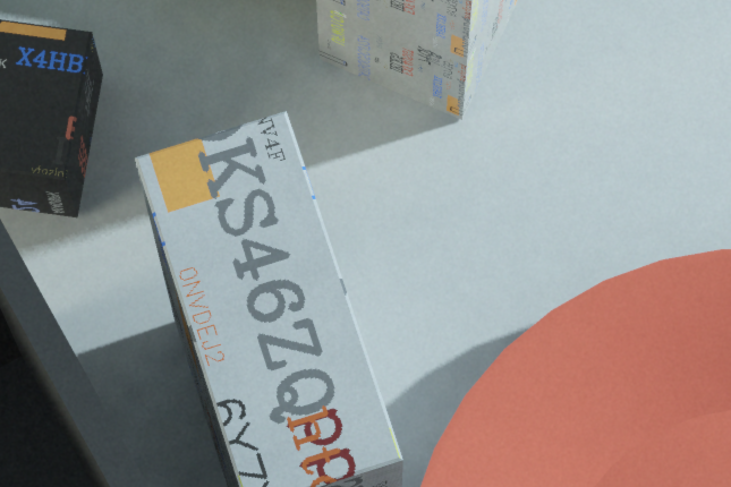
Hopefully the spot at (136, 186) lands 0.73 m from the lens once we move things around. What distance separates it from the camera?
0.969 m.

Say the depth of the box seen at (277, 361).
0.784 m.

